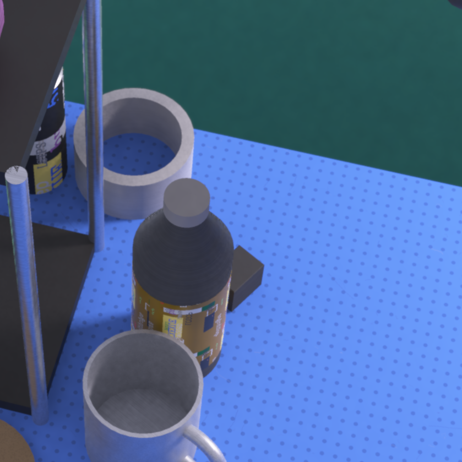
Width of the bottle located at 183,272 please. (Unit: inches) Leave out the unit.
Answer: 2.6
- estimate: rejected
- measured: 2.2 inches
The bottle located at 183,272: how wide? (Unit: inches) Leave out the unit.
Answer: 2.2
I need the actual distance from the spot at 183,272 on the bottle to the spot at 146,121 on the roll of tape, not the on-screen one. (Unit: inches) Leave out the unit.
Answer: 8.7
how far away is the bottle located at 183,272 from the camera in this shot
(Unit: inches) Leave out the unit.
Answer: 32.4
